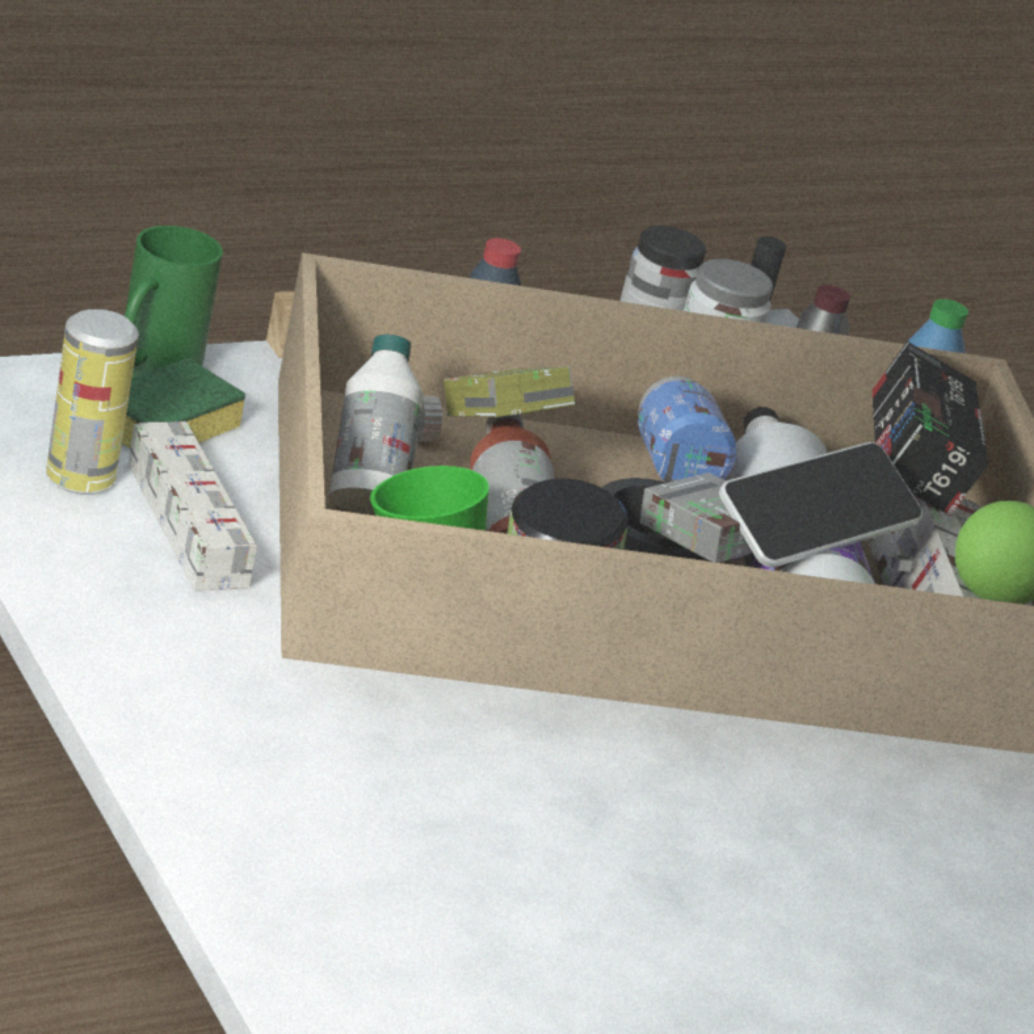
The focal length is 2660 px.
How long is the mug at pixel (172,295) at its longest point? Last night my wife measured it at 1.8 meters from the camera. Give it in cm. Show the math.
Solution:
Distance from the camera = 180.0 cm, as given
Endpoints: (160, 367), (182, 227)
Apparent span = sqrt((182 - 160)^2 + (367 - 227)^2) = 142 px
Physical span = distance from the camera * apparent span / focal length = 180.0 * 142 / 2660 = 9.6 cm
